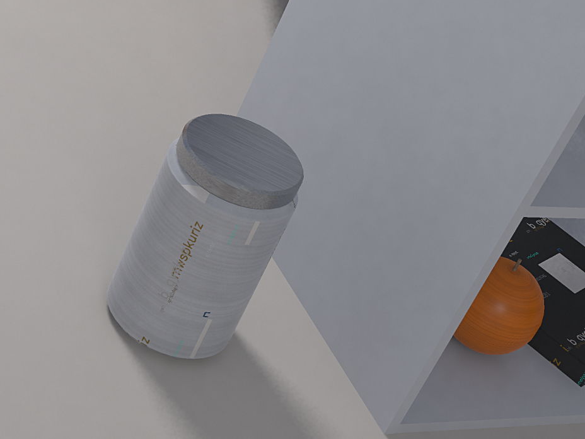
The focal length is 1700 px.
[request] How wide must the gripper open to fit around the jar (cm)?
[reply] 8.7
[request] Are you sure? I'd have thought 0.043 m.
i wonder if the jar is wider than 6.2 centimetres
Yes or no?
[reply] yes
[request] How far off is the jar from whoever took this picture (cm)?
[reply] 105.8
